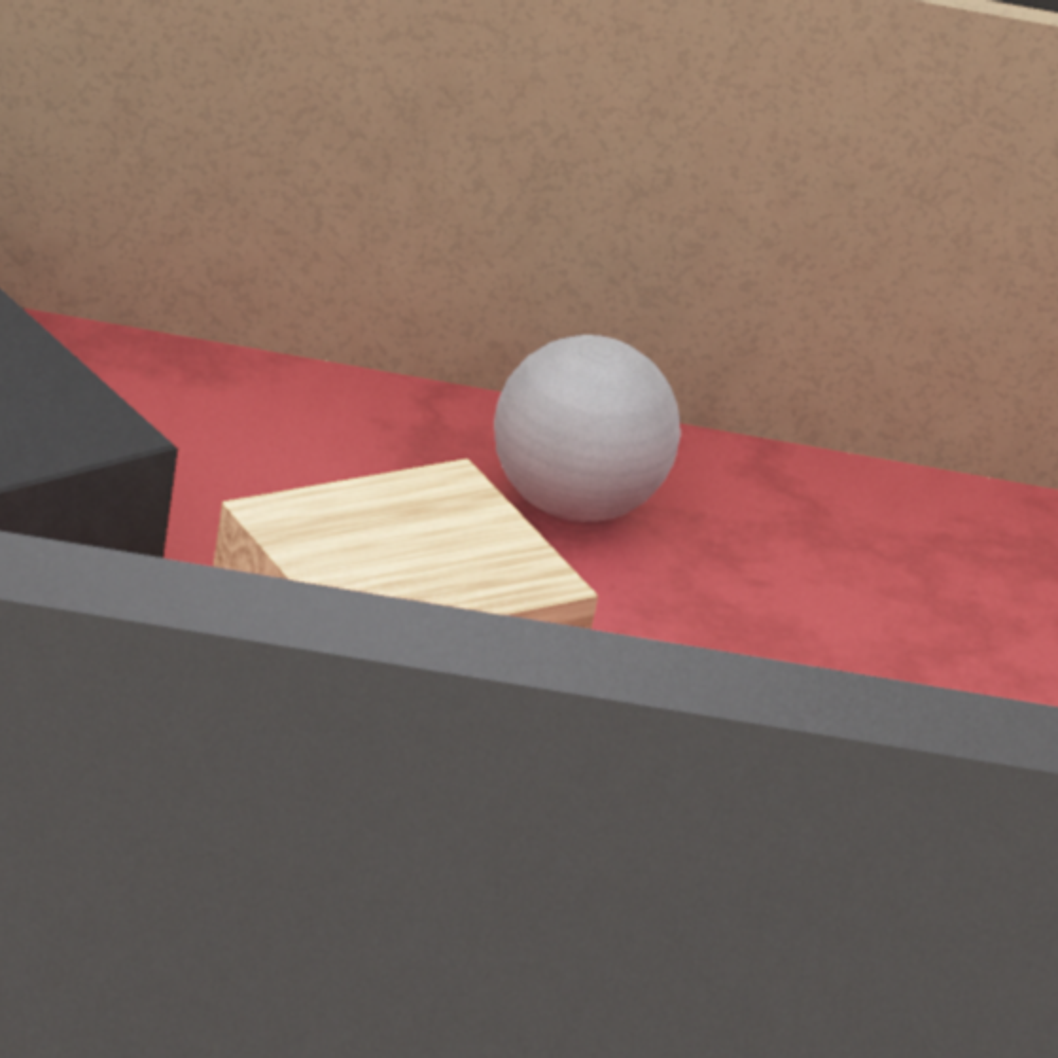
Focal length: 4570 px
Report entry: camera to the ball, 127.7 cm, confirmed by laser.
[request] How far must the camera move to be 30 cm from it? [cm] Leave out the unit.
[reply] 97.7
